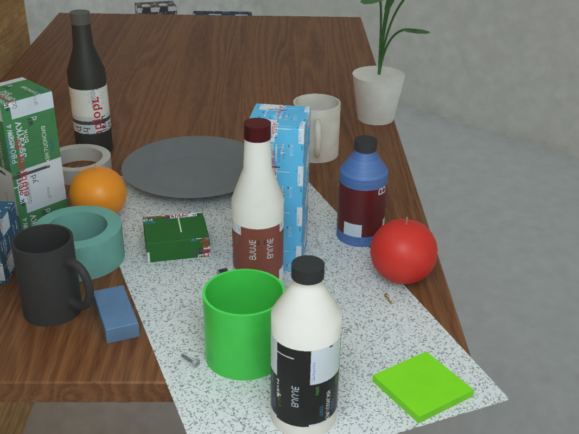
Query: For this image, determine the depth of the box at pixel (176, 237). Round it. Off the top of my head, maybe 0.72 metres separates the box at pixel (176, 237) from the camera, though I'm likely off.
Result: Its depth is about 1.06 metres.
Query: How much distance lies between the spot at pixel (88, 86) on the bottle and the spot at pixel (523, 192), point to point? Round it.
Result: 2.4 metres or so.
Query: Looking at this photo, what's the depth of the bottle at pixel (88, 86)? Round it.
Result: Estimated at 1.28 metres.
